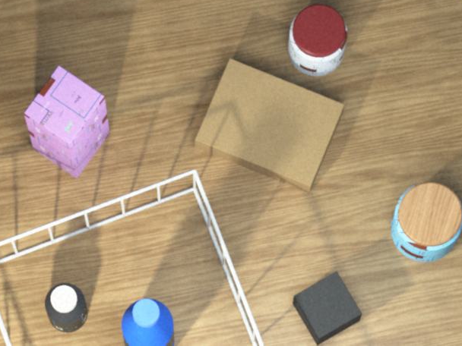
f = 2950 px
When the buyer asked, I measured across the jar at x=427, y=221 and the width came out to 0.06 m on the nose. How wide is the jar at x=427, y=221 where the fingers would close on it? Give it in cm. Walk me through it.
Physical span = 6.0 cm, as given
No estimate is needed, so the answer is 6.0 cm.
